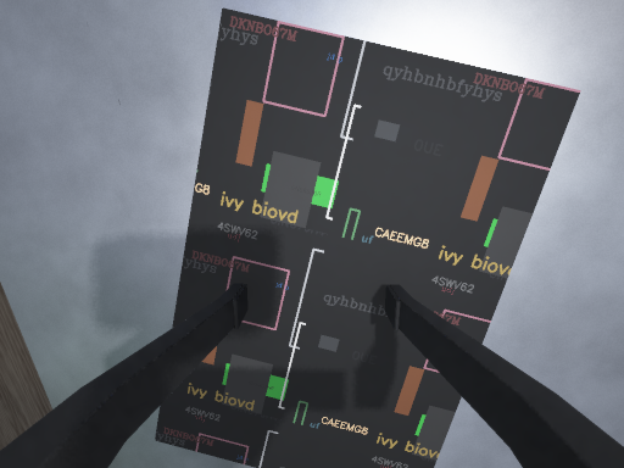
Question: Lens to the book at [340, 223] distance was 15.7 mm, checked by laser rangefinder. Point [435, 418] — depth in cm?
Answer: 17.4 cm, roughly.

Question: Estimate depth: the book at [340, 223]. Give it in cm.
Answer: That 15.7 mm doesn't fit this picture. I'd estimate 15.7 cm.

